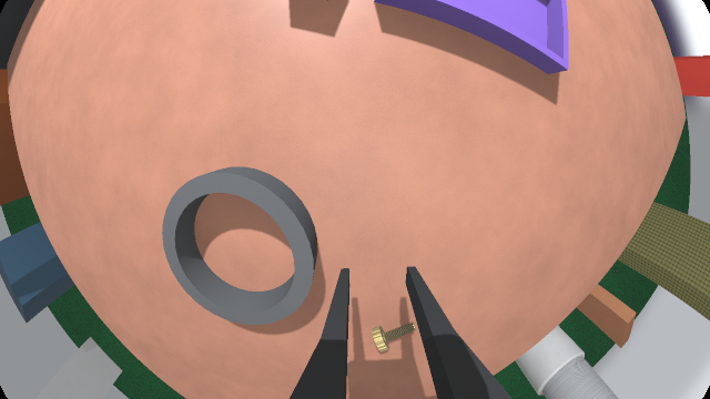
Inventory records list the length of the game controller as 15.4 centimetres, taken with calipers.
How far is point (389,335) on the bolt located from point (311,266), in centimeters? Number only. 8.3
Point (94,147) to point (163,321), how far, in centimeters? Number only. 16.6
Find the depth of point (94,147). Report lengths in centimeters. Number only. 12.2
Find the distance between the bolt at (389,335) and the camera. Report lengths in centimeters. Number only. 15.7
